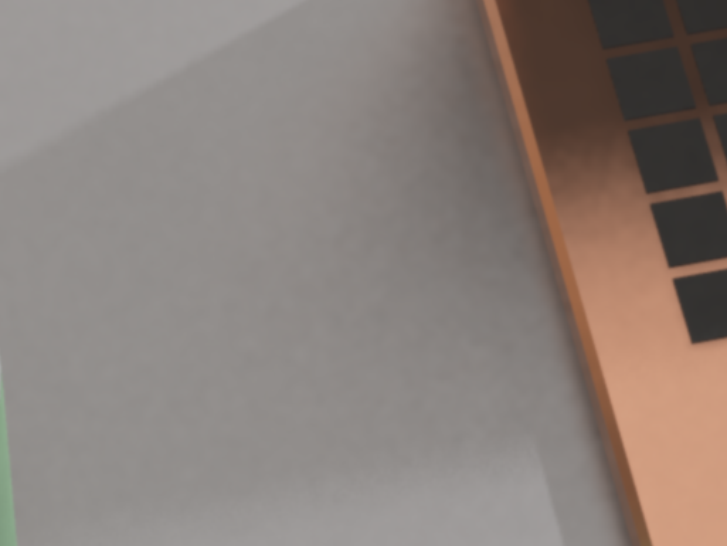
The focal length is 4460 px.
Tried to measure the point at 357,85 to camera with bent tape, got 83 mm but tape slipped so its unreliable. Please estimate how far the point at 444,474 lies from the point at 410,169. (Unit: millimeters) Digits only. 76
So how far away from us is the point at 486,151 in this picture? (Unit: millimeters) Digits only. 975
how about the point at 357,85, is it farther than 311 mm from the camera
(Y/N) Y.
